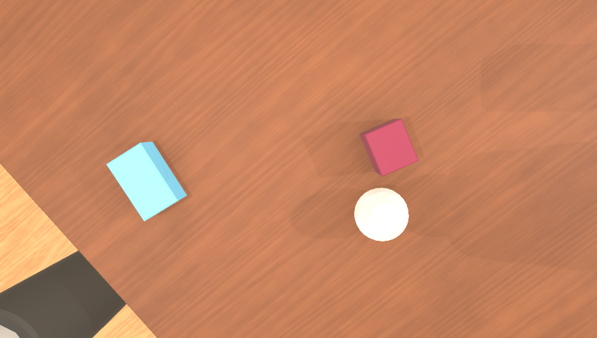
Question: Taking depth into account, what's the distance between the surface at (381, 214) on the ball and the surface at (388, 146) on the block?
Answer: 4.8 cm

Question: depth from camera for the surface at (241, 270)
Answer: 30.2 cm

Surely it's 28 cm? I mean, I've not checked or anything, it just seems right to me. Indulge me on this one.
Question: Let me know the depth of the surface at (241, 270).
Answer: 30.2 cm

